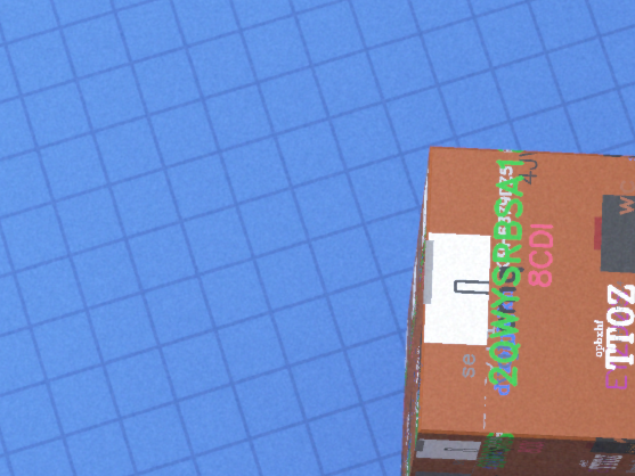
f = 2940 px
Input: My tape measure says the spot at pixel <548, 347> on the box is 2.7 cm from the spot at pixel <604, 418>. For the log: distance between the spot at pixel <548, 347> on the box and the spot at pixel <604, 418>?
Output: 2.7 cm
